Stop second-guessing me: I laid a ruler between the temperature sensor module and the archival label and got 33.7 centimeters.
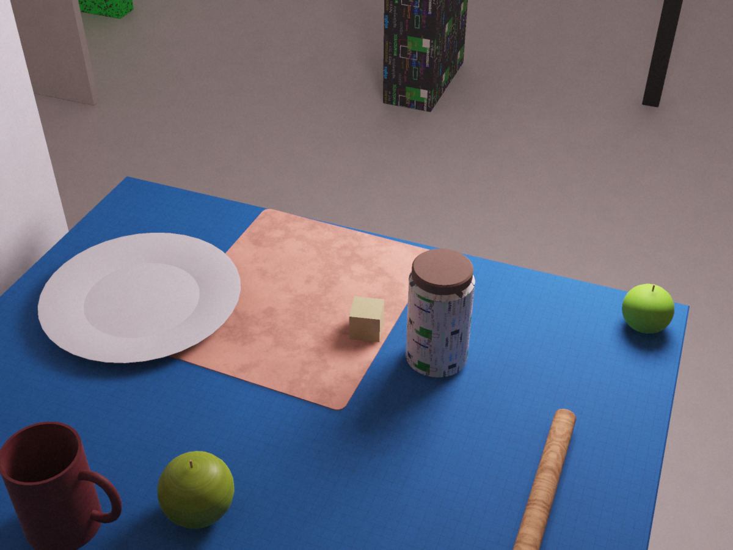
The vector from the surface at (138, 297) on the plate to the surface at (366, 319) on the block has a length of 31.4 centimeters.
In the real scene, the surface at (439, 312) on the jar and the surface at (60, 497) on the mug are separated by 44.3 centimeters, point to point.
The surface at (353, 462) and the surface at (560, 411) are 24.1 centimeters apart.
